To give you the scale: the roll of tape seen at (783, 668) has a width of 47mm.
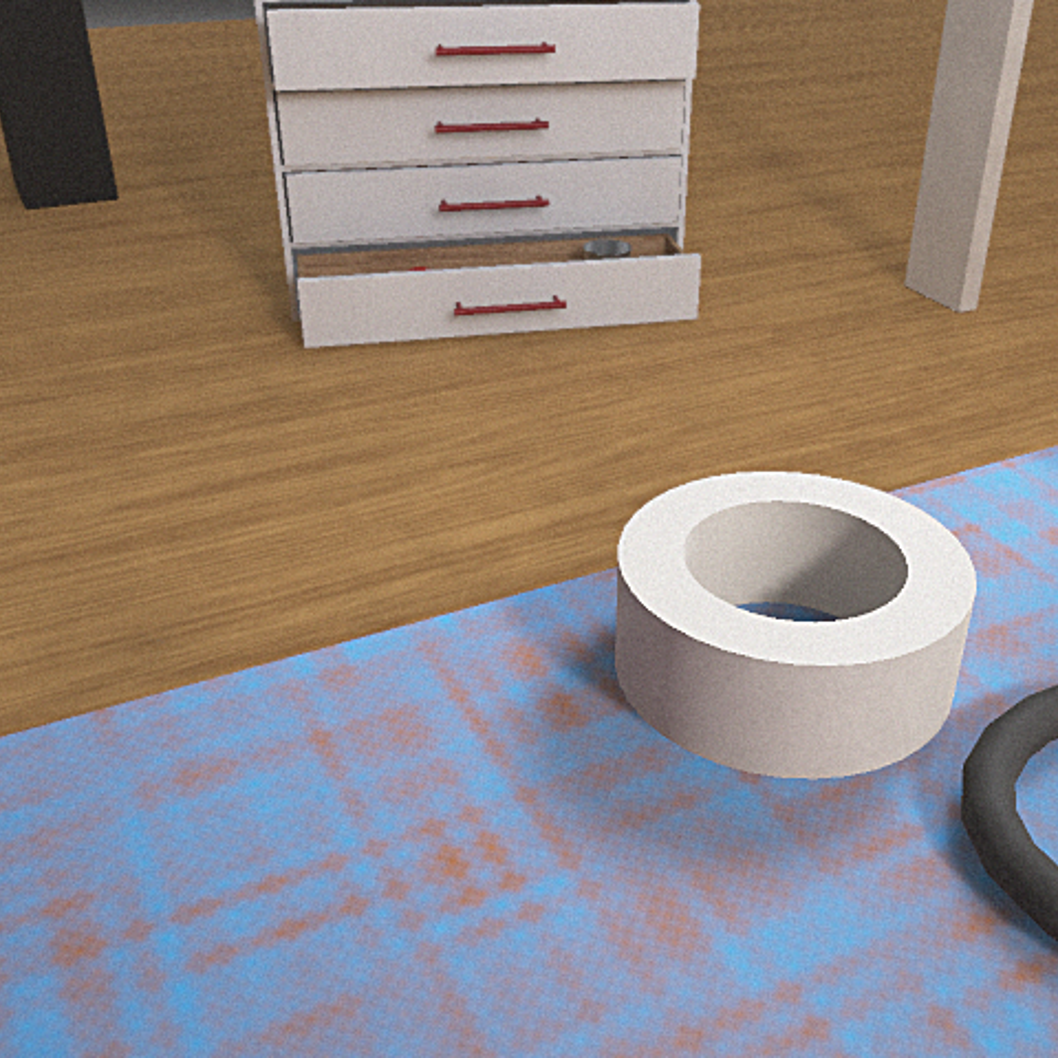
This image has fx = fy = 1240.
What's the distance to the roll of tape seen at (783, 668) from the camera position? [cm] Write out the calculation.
Real size = 4.7 cm (as stated)
Edges: (618, 619), (966, 630)
Size in pixels = sqrt((966 - 618)**2 + (630 - 619)**2) = 348 px
Depth = focal length * real size / size in pixels = 1240 * 4.7 / 348 = 16.7 cm
